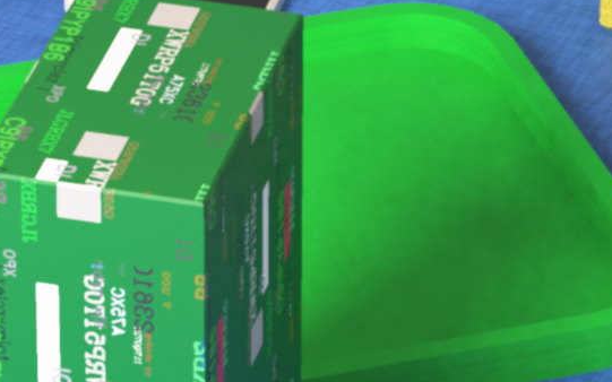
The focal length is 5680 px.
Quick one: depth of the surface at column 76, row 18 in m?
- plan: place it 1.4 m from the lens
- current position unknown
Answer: 1.5 m or so.
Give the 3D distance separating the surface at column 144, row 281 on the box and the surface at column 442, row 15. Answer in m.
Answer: Estimated: 0.4 m.
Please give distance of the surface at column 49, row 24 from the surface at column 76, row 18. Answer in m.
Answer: I'd say 0.3 m.
